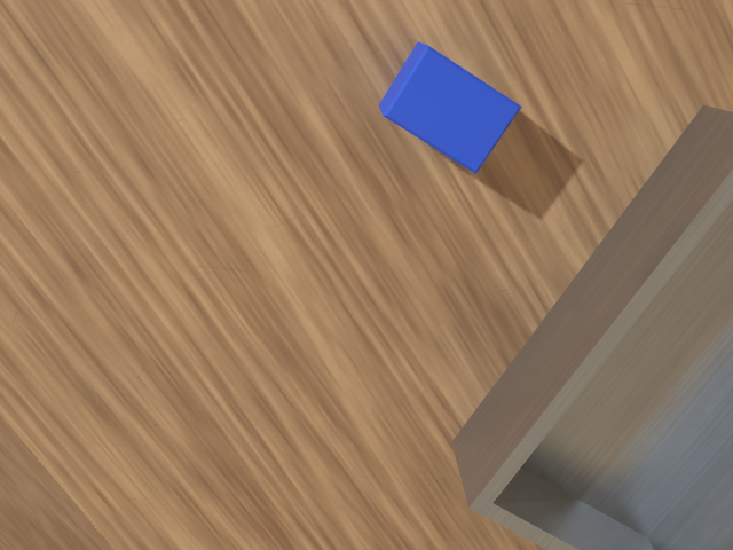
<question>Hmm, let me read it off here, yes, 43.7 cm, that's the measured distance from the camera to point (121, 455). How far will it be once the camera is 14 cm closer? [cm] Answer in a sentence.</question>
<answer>That comes to 29.7 cm.</answer>
